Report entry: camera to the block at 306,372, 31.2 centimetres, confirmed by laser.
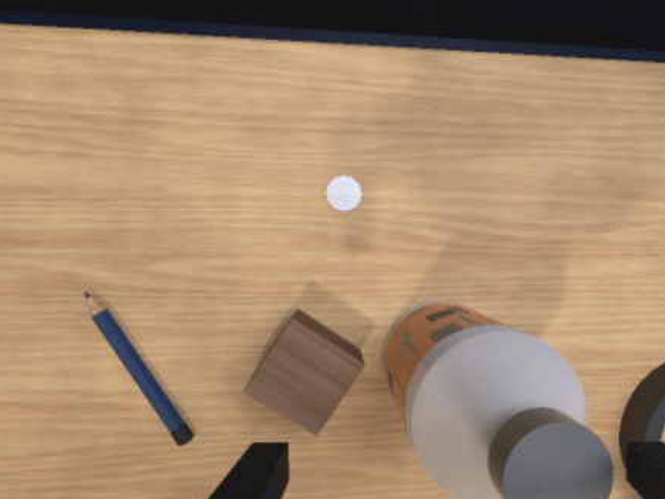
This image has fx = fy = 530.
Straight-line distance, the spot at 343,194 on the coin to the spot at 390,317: 9 centimetres.
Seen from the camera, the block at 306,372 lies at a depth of 31.2 centimetres.
